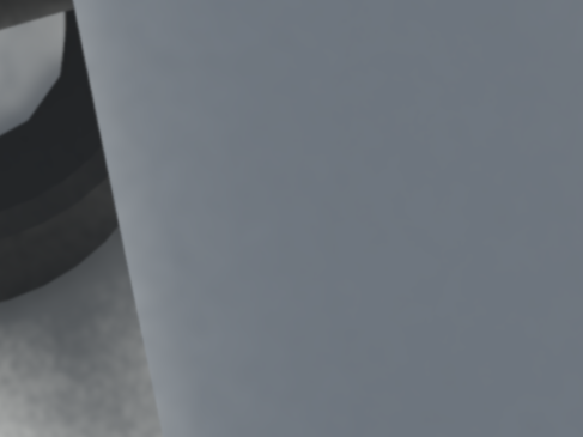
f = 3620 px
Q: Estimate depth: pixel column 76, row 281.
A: About 0.766 meters from the camera.
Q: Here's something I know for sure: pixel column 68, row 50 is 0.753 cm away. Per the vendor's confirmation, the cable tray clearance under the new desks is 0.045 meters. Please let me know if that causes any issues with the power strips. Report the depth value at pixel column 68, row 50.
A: About 0.753 meters, going by the photo. Is 0.753 cm a typo?
